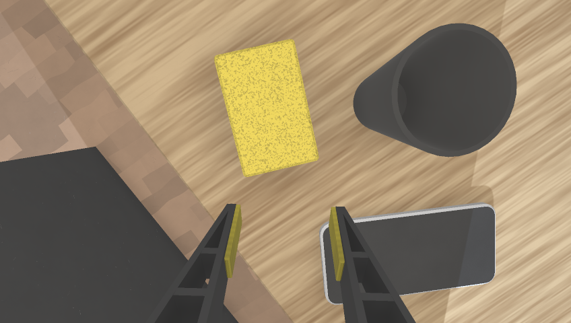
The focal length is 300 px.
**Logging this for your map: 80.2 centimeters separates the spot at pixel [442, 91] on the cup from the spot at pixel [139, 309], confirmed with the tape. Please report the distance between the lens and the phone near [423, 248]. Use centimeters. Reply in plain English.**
Depth: 31.3 centimeters.

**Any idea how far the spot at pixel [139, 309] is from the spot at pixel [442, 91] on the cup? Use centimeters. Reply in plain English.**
According to the information above, 80.2 centimeters.

